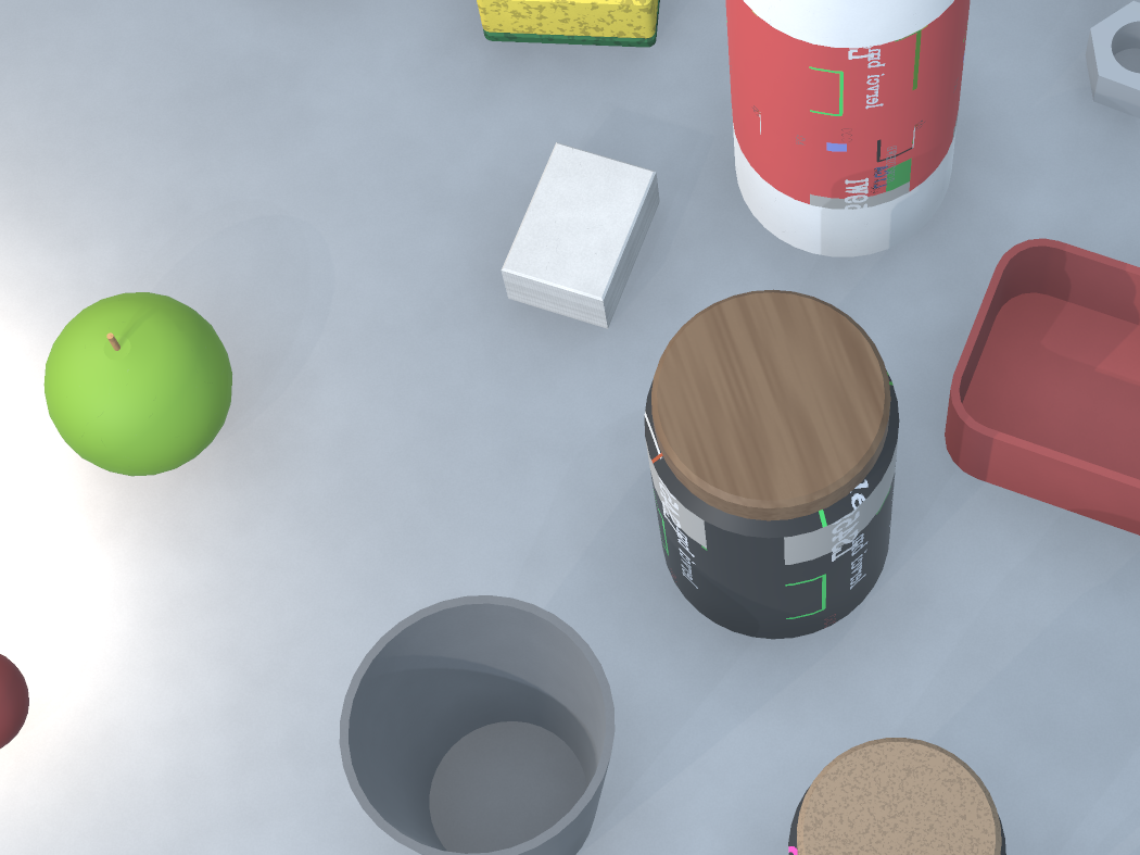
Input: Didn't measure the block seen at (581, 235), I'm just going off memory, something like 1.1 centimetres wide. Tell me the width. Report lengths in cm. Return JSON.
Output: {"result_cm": 4.6}
